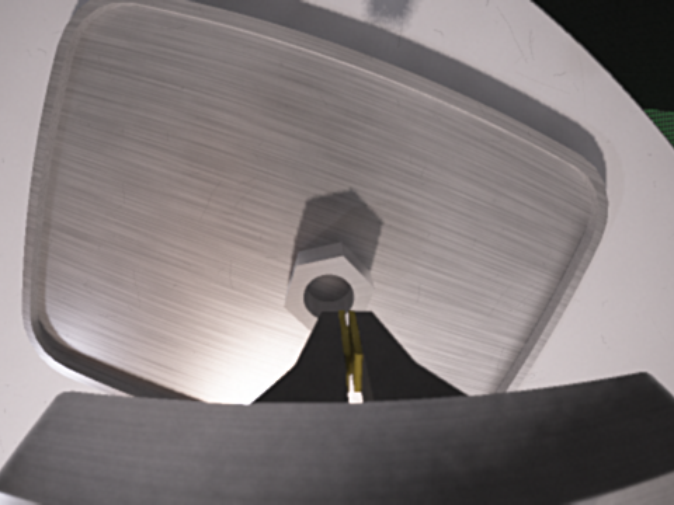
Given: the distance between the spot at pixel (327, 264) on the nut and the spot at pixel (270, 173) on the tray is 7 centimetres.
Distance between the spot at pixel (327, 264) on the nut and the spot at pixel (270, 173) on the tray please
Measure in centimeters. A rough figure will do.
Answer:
7 centimetres
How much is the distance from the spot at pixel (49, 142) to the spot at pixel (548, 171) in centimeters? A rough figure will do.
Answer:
approximately 35 centimetres
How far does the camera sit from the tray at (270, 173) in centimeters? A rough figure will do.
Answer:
approximately 28 centimetres
